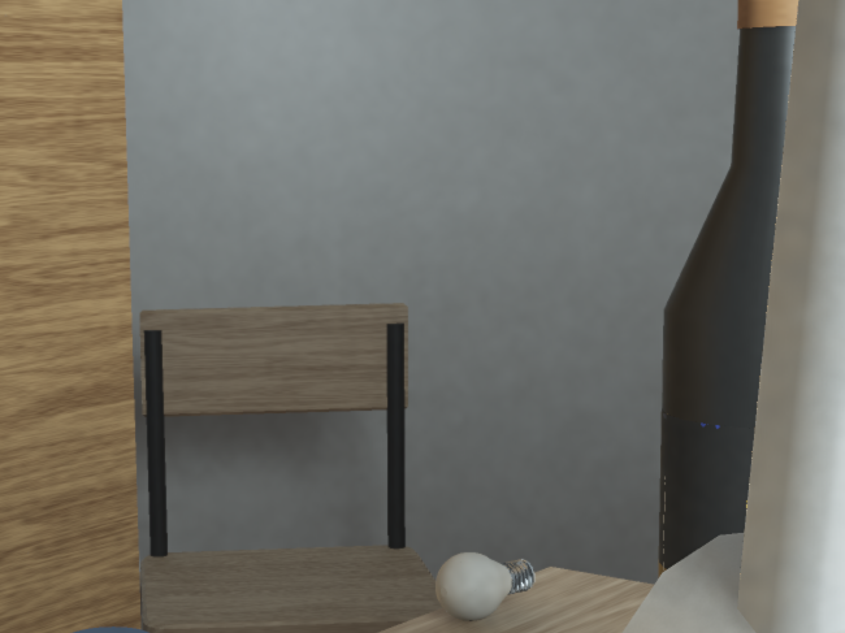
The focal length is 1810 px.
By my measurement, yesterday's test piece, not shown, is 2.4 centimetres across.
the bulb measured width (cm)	3
